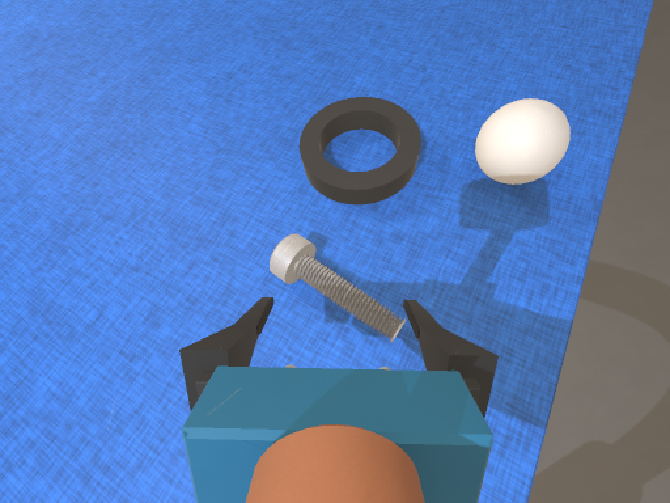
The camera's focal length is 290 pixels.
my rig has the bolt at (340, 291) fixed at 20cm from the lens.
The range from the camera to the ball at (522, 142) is 20cm.
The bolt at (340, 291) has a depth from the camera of 20cm.
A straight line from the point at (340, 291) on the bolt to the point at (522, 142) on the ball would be 16cm long.
